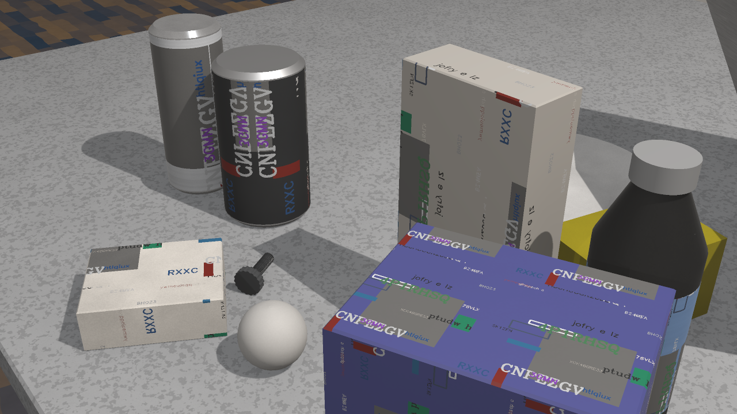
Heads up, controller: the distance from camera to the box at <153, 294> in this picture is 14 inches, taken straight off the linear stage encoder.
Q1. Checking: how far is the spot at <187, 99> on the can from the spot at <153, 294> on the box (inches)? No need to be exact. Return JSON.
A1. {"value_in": 5}

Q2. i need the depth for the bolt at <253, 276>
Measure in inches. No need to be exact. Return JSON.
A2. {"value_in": 15}

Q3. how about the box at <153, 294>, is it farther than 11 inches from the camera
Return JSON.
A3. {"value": true}

